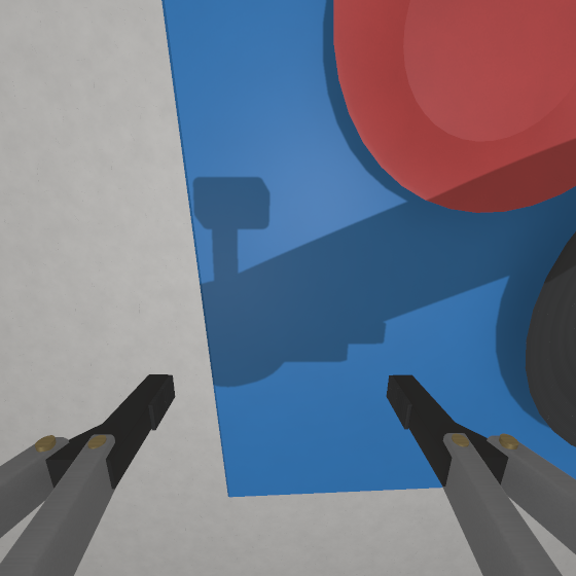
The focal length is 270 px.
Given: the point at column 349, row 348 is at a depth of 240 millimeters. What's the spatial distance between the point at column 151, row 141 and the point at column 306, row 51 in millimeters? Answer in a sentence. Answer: I get 952 millimeters.
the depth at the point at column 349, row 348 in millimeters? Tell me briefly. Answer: 240 millimeters from the camera.
